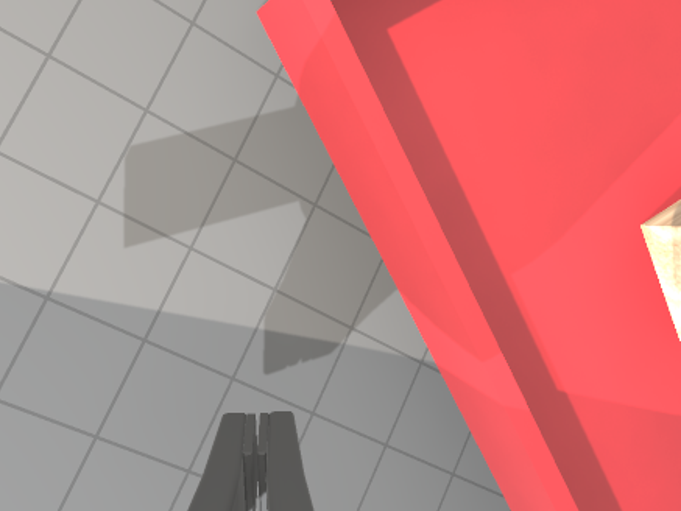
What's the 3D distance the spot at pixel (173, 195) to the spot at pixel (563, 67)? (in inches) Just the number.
5
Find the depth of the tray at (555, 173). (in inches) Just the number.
9
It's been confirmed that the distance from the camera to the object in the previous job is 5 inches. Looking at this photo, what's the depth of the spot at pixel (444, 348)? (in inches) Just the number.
8
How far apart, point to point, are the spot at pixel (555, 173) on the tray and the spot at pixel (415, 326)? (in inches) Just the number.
3
